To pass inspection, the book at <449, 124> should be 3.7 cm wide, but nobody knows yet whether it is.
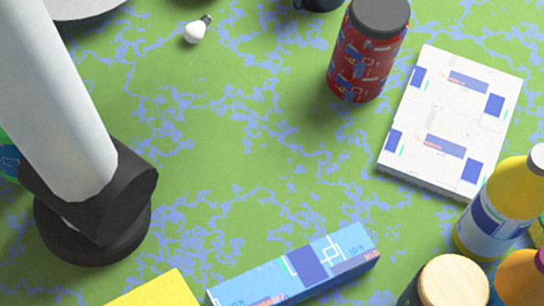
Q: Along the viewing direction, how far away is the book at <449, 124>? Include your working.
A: Actual size ≈ 12.9 cm
Edges: (399, 105), (501, 144)
Apparent size = sqrt((501 - 399)^2 + (144 - 105)^2) = 109 px
Focal length ≈ 880 px
Distance from the camera = focal length * actual size / apparent size = 880 * 12.9 / 109 = 104.1 cm
